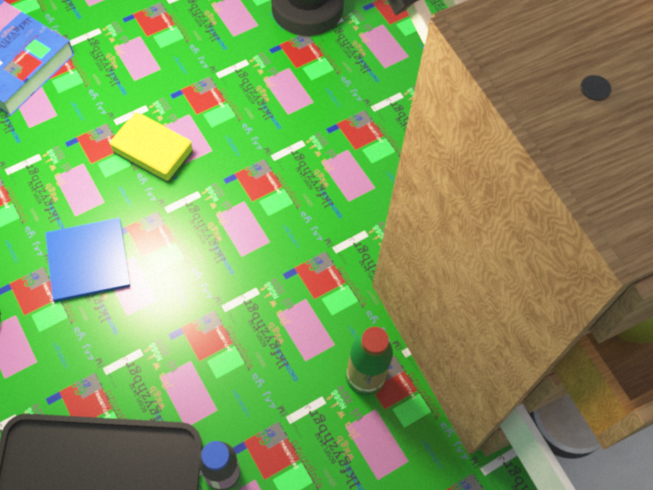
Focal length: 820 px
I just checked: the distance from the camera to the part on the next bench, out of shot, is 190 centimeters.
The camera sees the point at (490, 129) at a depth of 62.1 centimeters.
